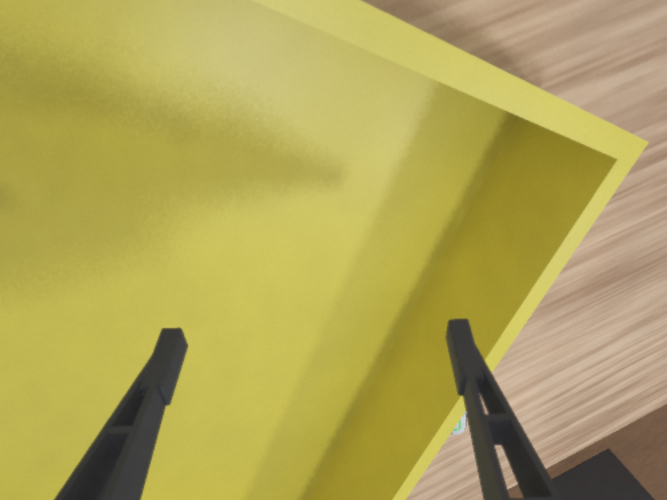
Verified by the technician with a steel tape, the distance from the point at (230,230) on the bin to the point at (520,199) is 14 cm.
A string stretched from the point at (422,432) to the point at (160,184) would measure 19 cm.
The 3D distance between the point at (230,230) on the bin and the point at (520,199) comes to 14 cm.
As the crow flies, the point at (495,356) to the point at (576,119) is 12 cm.
